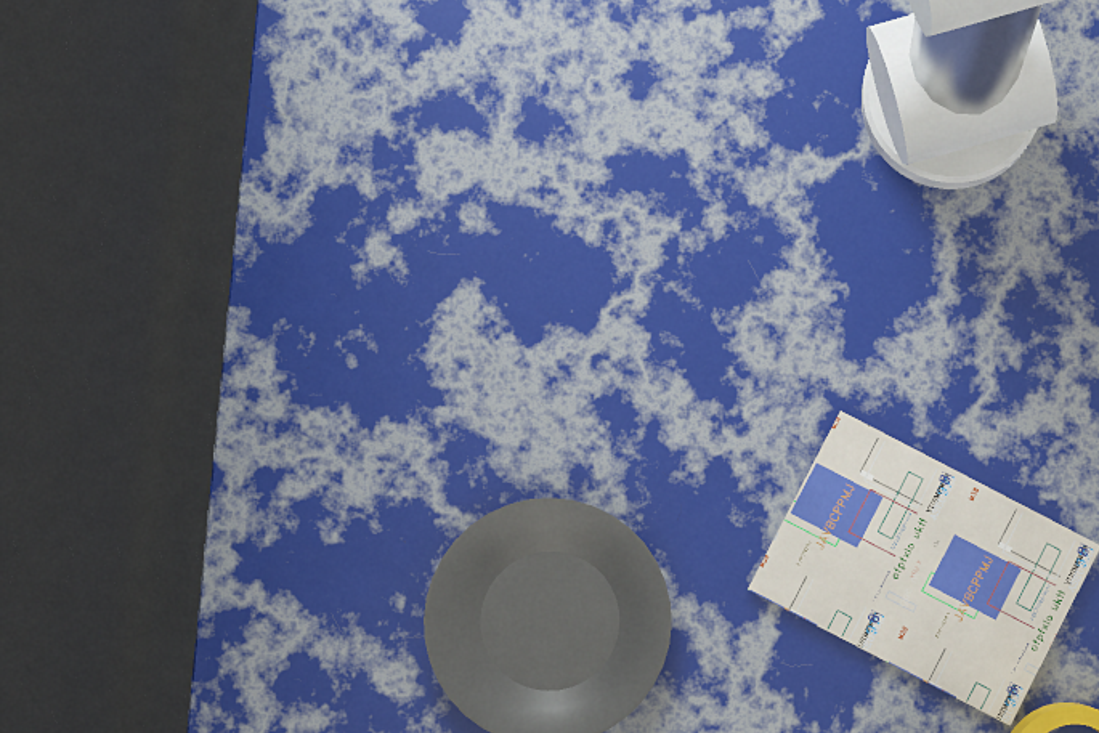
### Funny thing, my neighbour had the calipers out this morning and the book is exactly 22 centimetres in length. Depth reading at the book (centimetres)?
167 centimetres

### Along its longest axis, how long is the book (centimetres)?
22 centimetres

